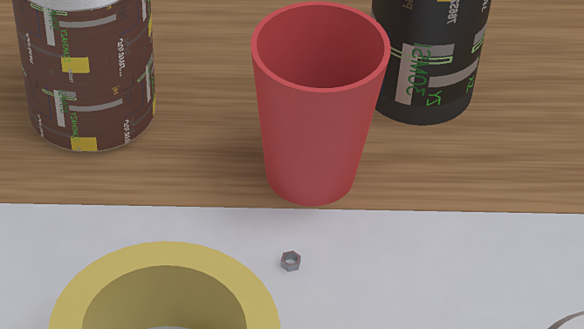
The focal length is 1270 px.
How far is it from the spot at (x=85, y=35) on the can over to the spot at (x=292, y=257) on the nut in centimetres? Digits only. 15.8
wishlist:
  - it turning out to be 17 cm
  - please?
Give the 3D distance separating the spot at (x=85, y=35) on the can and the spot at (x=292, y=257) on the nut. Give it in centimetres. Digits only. 15.8
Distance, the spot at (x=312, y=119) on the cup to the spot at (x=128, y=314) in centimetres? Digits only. 13.4
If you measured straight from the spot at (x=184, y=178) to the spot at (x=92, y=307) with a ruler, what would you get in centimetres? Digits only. 13.7
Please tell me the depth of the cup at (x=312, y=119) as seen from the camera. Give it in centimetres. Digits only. 64.1
